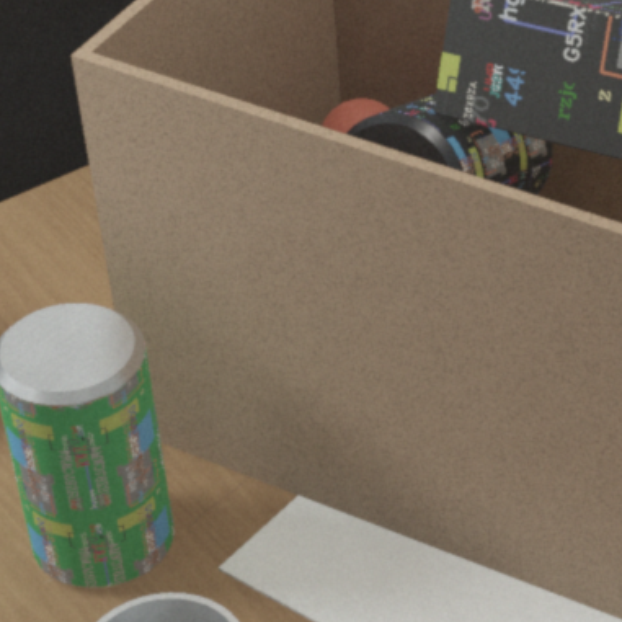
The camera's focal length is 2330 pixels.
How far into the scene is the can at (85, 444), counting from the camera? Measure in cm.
around 100.2 cm
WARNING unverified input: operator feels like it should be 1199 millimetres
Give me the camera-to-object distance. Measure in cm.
around 100.2 cm
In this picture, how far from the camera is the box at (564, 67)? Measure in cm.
around 100.1 cm
